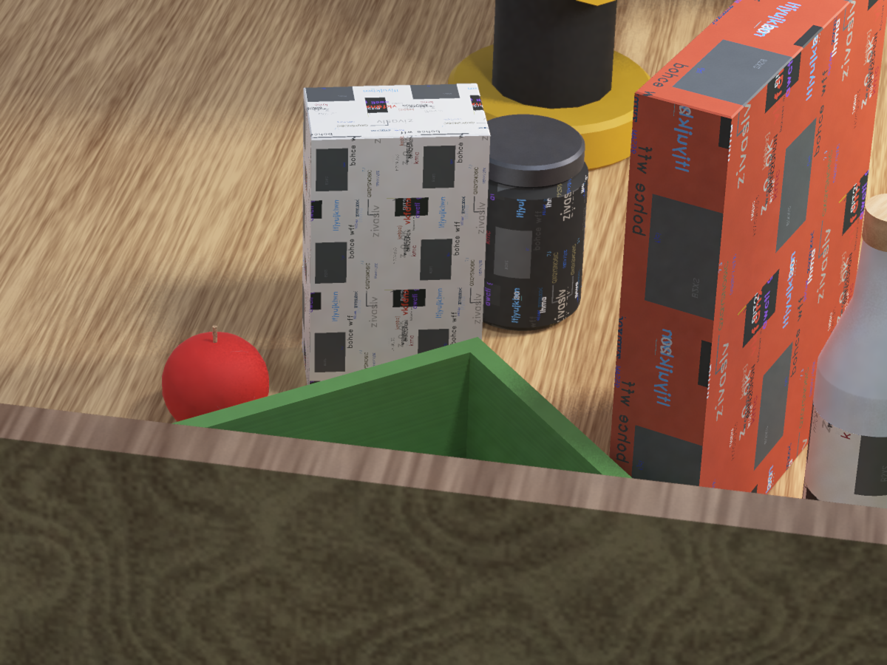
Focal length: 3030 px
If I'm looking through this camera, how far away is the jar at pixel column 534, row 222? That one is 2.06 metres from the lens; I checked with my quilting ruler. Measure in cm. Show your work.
Distance ≈ 206.0 cm (as stated)
No estimate is needed, so the answer is 206.0 cm.
